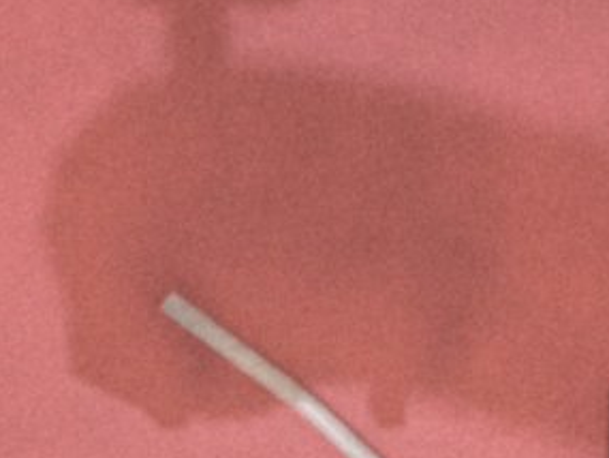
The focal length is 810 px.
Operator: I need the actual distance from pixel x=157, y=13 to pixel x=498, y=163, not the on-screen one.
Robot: approx. 9.8cm
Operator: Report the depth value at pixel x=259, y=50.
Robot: approx. 21.6cm
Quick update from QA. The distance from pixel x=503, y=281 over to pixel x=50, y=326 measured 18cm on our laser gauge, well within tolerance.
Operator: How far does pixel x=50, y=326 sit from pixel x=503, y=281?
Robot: 18cm
